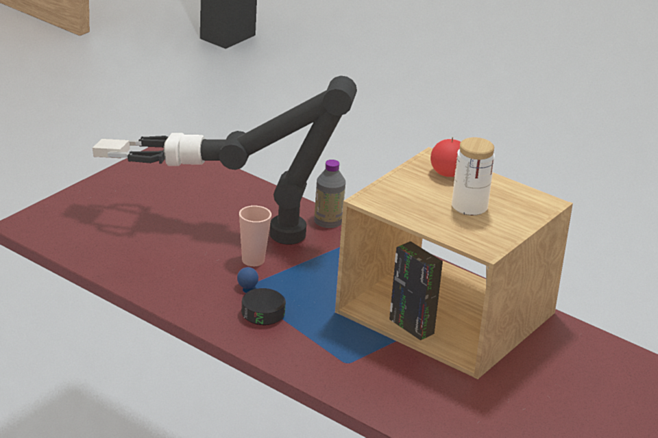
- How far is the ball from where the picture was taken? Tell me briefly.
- Depth: 3.1 m.
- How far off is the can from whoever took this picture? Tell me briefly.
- 3 m or so.
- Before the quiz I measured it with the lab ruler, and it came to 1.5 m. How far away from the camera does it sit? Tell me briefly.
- Depth: 1.5 m.
